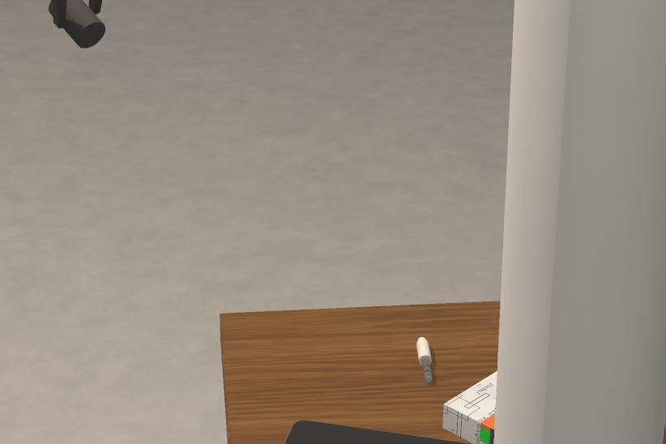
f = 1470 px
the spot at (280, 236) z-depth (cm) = 284.4
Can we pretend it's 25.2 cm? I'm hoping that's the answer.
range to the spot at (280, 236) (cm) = 284.4
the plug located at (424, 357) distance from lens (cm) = 124
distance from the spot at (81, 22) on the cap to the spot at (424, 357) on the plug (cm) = 48.5
